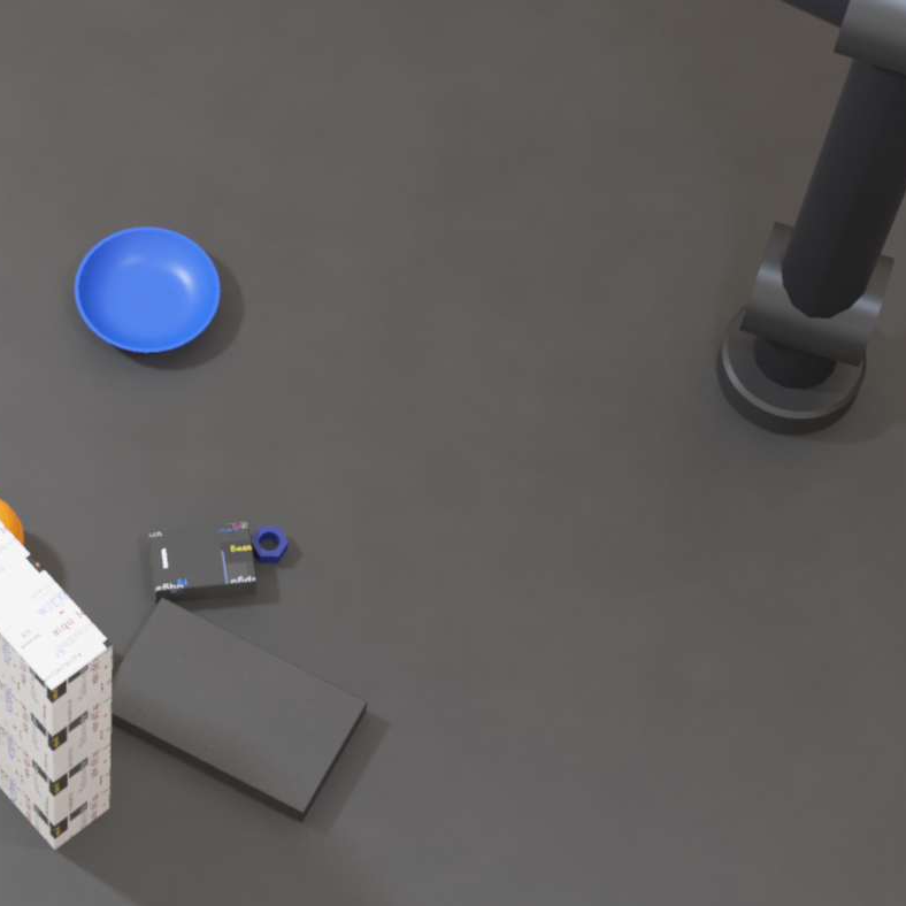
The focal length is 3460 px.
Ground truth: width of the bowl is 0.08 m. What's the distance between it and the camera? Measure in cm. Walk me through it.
Physical span: about 8.0 cm (given)
Opposite edges: (75, 289), (219, 289)
Apparent span = 219 - 75 = 144 px
Depth = focal length * physical span / apparent span = 3460 * 8.0 / 144 = 192.2 cm
